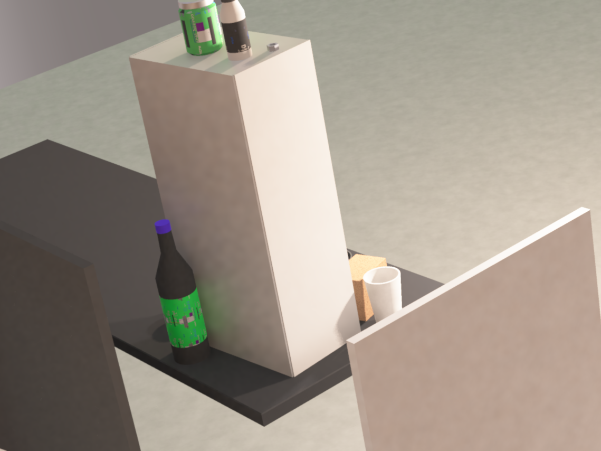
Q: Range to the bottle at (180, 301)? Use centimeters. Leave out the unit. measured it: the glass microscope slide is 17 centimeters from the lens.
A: 296
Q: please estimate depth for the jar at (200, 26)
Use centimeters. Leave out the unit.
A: 276
